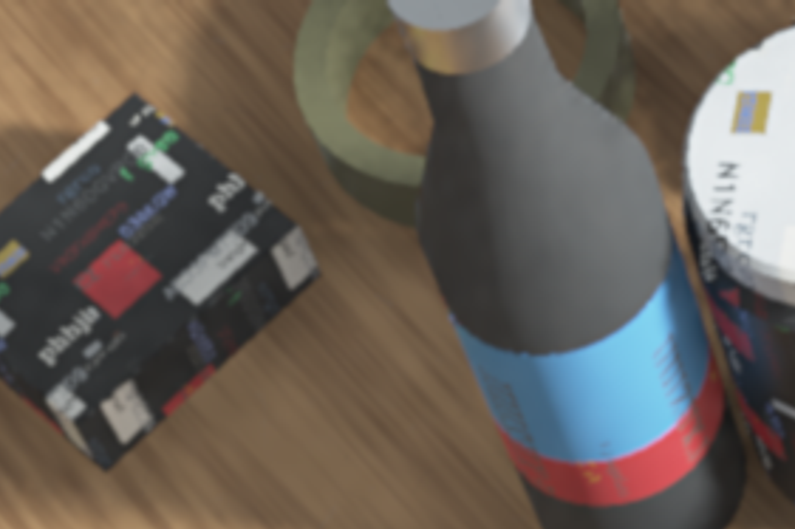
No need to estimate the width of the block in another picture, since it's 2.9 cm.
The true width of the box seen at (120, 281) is 8.7 cm.
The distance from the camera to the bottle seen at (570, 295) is 100.6 cm.
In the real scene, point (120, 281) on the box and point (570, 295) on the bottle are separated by 20.9 cm, point to point.
